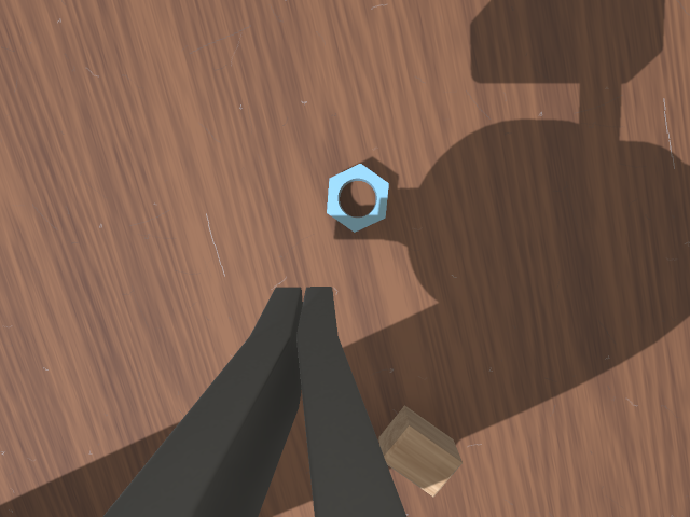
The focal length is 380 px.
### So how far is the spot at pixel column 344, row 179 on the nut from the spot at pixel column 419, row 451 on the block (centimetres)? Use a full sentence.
Going straight from the spot at pixel column 344, row 179 on the nut to the spot at pixel column 419, row 451 on the block covers 12.6 cm.

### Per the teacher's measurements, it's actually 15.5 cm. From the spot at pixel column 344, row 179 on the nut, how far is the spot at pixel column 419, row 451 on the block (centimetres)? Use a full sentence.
In the real scene, the spot at pixel column 344, row 179 on the nut and the spot at pixel column 419, row 451 on the block are separated by 15.5 cm, point to point.

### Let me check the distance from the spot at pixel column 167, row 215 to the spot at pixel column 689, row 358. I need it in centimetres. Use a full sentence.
The segment joining the spot at pixel column 167, row 215 and the spot at pixel column 689, row 358 has a length of 31.8 cm.

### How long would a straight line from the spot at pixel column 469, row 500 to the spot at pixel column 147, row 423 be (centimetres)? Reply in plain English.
Straight-line distance, the spot at pixel column 469, row 500 to the spot at pixel column 147, row 423: 21.1 cm.

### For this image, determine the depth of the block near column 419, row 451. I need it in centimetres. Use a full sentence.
The camera sees the block near column 419, row 451 at a depth of 20.9 cm.

